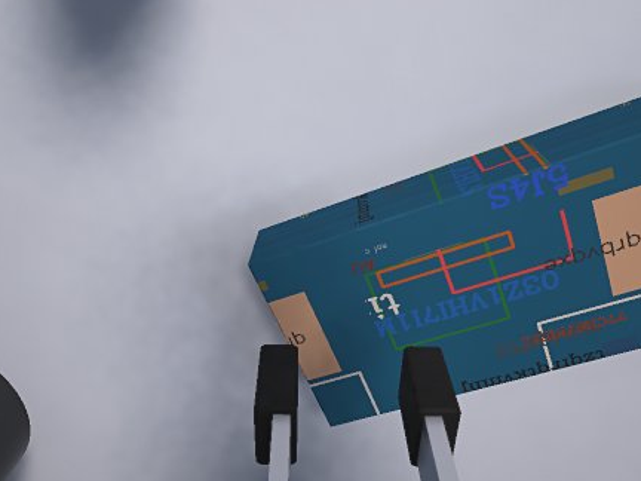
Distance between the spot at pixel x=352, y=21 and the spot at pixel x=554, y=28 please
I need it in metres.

0.063m

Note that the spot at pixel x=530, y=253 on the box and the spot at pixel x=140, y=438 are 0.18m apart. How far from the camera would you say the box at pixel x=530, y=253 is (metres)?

0.165m

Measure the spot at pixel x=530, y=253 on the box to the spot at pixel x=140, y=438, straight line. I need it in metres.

0.18m

